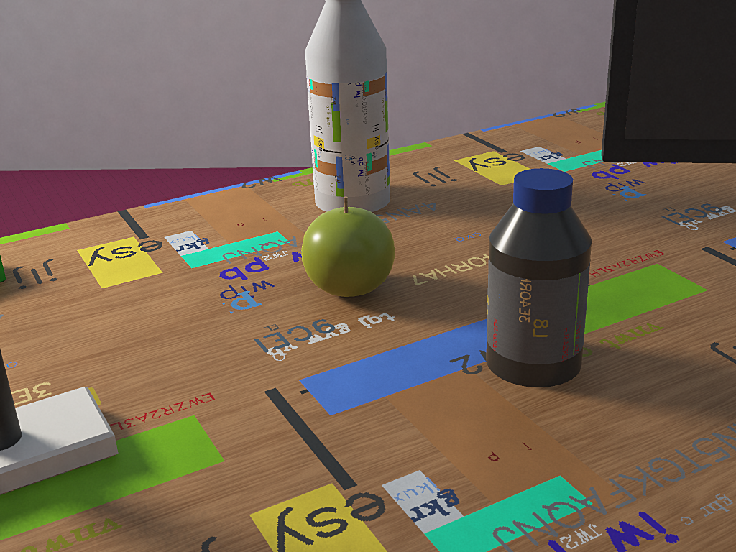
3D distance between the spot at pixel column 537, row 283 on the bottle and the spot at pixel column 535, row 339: 3 centimetres
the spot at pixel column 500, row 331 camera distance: 51 centimetres
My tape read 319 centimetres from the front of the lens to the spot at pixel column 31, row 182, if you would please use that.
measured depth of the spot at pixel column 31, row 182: 319 centimetres
